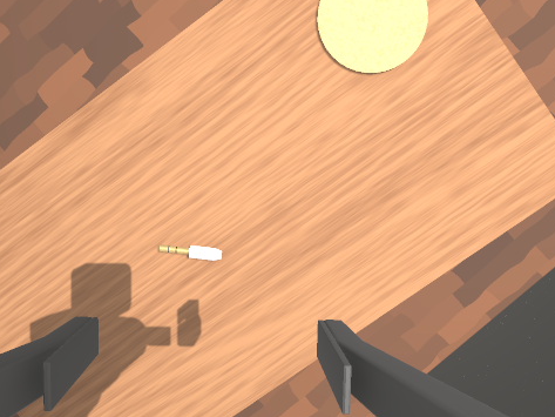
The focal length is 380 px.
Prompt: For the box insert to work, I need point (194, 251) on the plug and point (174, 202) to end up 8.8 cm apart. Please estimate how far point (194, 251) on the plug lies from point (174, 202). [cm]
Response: Measured point to point, point (194, 251) on the plug and point (174, 202) are 5.2 cm apart.

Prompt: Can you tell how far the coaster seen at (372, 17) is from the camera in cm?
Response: The z-distance from the camera to the coaster seen at (372, 17) is 35.7 cm.

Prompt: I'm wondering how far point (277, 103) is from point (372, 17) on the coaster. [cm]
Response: A straight line from point (372, 17) on the coaster to point (277, 103) would be 11.6 cm long.

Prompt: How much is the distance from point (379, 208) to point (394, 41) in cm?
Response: A straight line from point (379, 208) to point (394, 41) would be 15.4 cm long.

